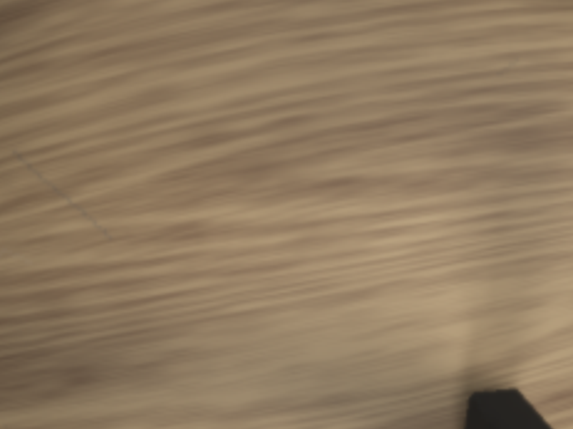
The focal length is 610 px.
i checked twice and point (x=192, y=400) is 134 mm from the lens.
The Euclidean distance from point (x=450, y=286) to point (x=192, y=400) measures 65 mm.
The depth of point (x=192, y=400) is 134 mm.
